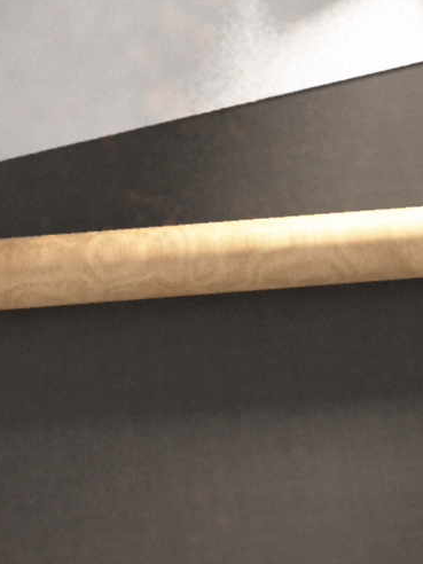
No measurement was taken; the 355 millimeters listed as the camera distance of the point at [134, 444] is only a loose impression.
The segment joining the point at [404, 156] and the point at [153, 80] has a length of 99 millimeters.
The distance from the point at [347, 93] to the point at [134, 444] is 159 millimeters.
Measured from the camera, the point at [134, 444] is 639 millimeters away.
